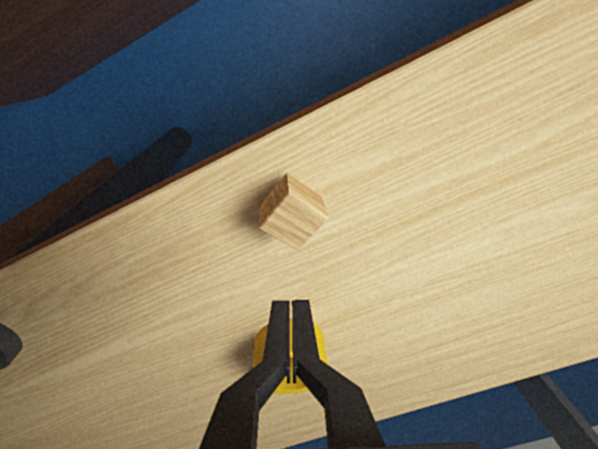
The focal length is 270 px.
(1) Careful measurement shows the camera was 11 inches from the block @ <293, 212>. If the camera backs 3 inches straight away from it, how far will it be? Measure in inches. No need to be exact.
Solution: 14 inches
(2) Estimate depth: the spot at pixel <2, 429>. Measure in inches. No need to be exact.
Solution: ~23 inches
